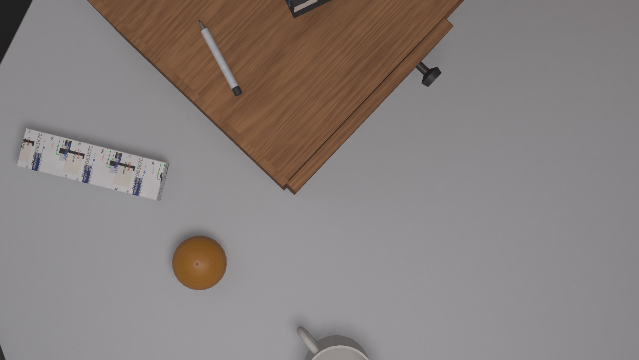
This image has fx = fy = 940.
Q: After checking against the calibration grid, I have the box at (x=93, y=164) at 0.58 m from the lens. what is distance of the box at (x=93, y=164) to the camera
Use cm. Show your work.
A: Distance from the camera ≈ 58.0 cm (as stated)
Answer: 58.0 cm
